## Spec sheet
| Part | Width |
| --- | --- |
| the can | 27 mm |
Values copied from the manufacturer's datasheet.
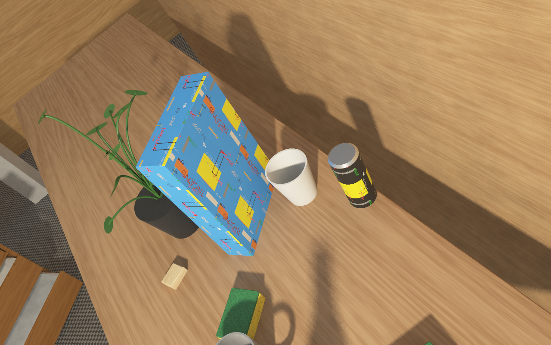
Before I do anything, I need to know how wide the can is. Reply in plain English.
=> The span of the can from edge to edge is 27 mm.
